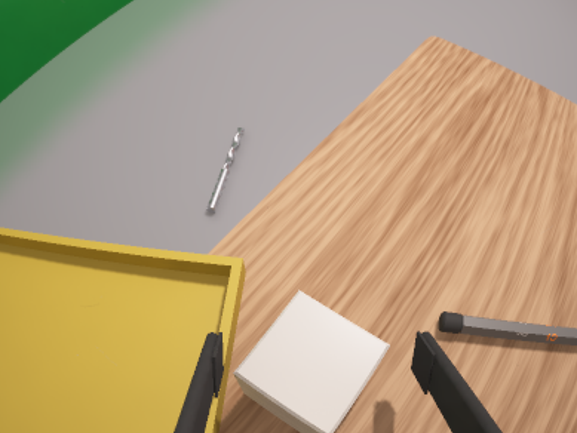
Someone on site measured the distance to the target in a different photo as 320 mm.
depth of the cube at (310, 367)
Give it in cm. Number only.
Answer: 14.5
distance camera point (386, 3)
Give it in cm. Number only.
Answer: 38.2
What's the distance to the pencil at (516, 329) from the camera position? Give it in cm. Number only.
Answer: 18.1
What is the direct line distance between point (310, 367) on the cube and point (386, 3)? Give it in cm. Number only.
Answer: 37.1
